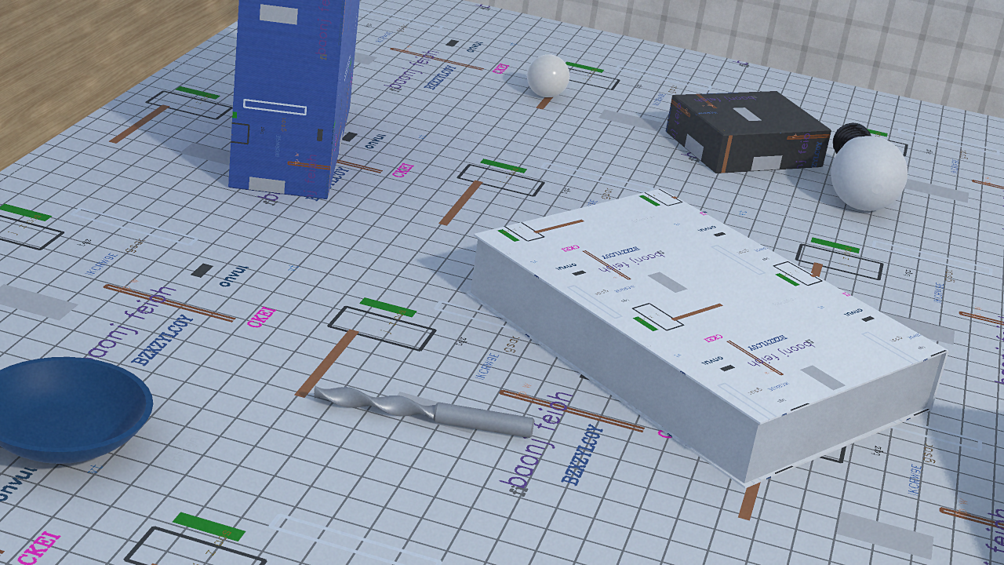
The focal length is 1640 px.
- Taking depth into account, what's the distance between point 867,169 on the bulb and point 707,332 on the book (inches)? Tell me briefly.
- Around 10.7 inches, point to point.
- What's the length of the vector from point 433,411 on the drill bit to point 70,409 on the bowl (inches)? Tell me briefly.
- The distance is about 6.4 inches.
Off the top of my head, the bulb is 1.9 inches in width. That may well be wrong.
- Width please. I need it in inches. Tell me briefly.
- About 1.8 inches.
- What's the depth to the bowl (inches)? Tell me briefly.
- 28.4 inches, roughly.
